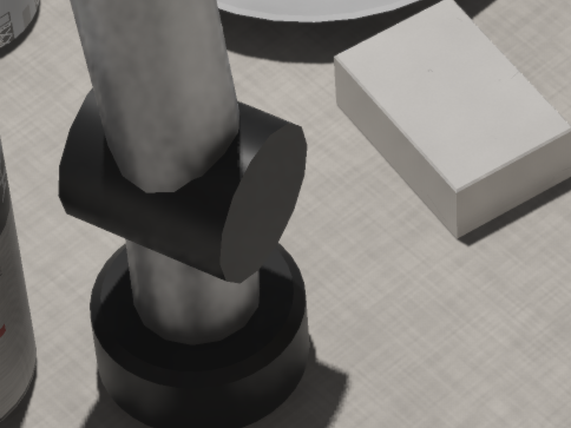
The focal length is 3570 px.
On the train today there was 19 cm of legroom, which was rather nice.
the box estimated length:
8 cm.
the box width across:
6 cm.
